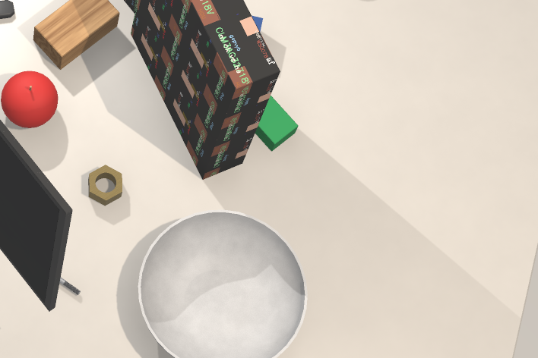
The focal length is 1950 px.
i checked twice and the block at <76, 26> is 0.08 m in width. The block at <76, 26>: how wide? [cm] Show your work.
True size ≈ 8.0 cm (from the question)
Answer: 8.0 cm
